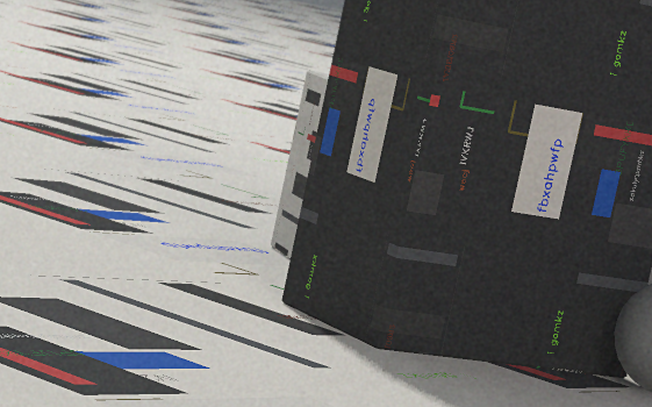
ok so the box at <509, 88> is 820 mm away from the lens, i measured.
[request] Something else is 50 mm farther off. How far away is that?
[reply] 870 mm
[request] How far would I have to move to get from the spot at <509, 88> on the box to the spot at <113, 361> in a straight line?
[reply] 191 mm
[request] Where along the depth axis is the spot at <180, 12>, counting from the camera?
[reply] 3325 mm
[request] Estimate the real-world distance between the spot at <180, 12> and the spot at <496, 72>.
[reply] 2530 mm
